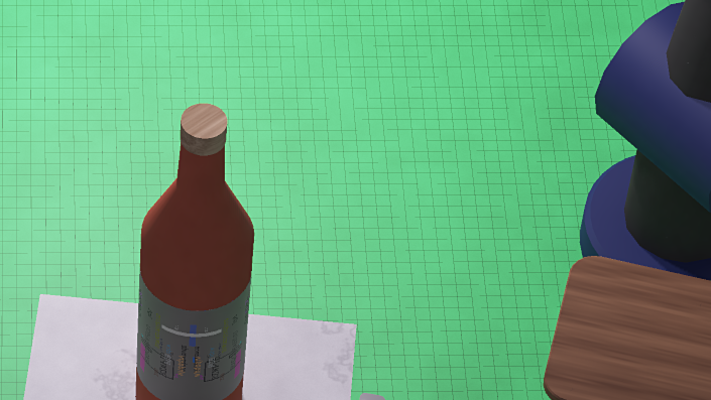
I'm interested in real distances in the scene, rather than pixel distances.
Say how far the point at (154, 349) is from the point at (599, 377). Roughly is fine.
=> ~0.3 m
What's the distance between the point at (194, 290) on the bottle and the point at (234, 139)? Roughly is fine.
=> About 0.3 m.
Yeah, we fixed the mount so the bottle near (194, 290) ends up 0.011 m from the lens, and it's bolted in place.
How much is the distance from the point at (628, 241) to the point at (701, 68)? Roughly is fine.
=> About 0.2 m.
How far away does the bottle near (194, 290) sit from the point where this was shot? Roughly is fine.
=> That 0.011 m doesn't fit this picture. I'd estimate 2.2 m.
